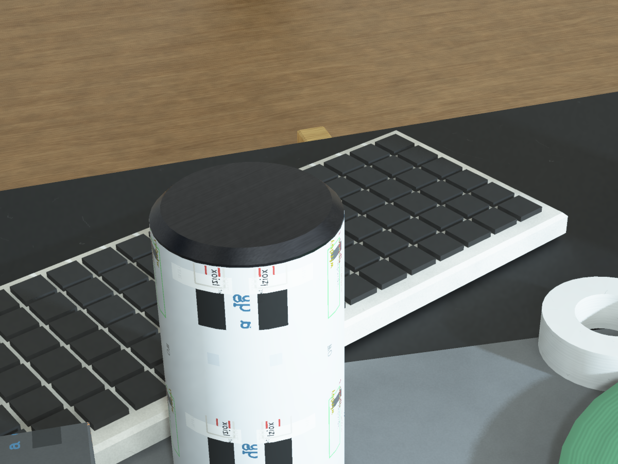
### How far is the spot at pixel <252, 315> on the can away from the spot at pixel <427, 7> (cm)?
320.5 cm

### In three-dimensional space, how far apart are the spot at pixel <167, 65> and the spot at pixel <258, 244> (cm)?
282.3 cm

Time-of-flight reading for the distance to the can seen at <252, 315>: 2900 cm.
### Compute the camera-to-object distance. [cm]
About 36.9 cm, going by the photo. Is 2900 cm a typo?

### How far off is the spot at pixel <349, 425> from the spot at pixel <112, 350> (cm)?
10.7 cm

